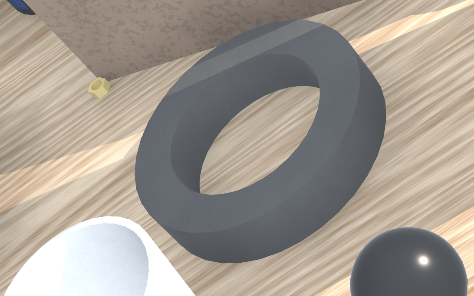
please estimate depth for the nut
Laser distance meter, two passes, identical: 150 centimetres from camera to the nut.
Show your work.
Depth = 150.0 cm (your figure)
So the depth is 150.0 cm.
